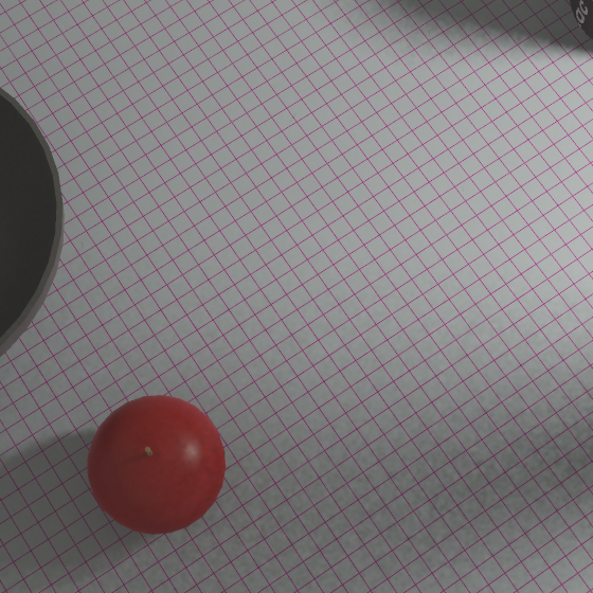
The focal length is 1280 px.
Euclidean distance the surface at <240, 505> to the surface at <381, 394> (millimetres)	93
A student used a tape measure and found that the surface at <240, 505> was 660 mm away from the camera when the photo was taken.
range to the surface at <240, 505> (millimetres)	660
